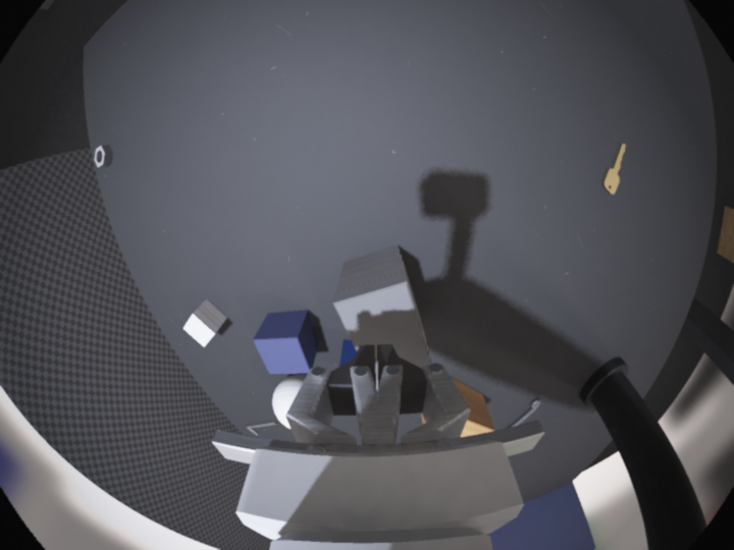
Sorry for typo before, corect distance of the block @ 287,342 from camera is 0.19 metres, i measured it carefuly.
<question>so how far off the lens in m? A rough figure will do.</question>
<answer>The stated value is 0.19 metres.</answer>
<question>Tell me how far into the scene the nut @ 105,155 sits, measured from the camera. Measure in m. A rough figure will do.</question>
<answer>0.15 metres.</answer>
